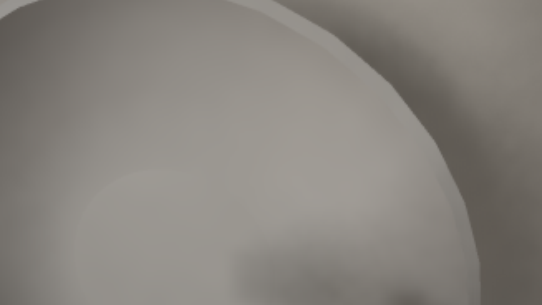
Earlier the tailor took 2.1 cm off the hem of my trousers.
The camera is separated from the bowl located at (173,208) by 13.4 cm.
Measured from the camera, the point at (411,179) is 10 cm away.
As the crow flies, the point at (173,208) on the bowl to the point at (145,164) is 1.5 cm.
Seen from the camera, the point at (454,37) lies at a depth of 12.3 cm.
